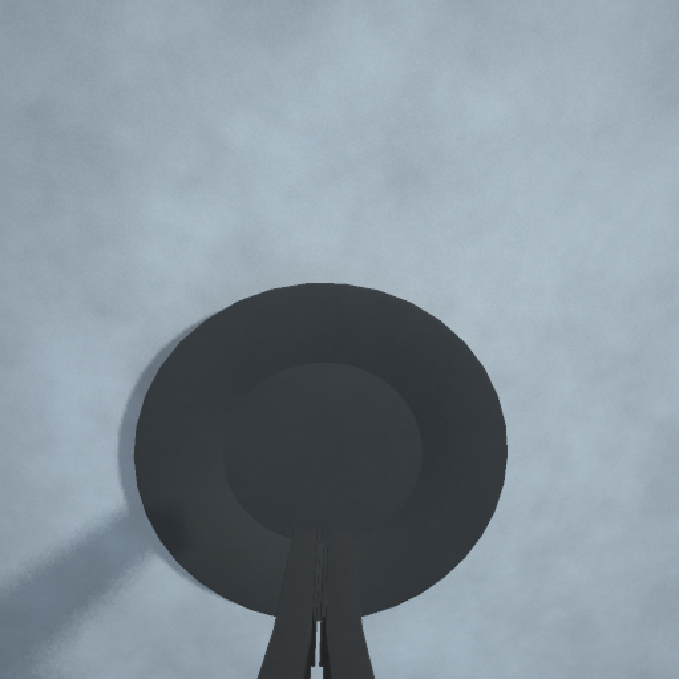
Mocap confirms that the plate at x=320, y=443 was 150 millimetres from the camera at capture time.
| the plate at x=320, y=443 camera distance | 150 millimetres |
